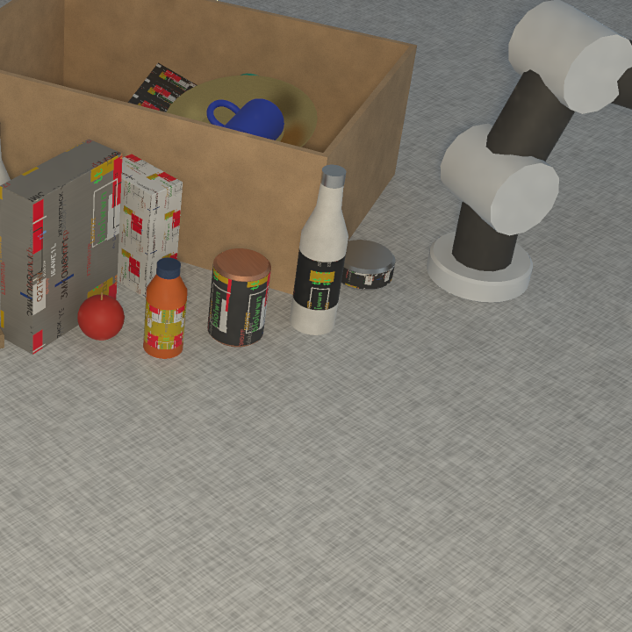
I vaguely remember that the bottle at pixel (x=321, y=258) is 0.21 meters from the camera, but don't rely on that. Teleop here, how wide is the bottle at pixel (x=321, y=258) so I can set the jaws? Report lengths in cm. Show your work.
Depth ~ 176.3 cm
Endpoints: (299, 246), (345, 253)
Apparent span = sqrt((345 - 299)**2 + (253 - 246)**2) = 47 px
Focal length ~ 1380 px
Real span = depth * apparent span / focal length = 176.3 * 47 / 1380 = 6.0 cm
